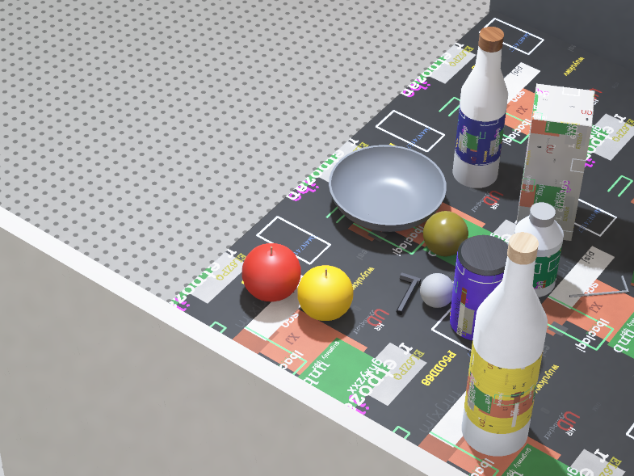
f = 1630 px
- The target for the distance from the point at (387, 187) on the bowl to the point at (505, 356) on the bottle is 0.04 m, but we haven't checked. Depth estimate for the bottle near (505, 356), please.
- 1.71 m.
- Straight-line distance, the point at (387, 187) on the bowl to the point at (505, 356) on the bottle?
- 0.48 m.
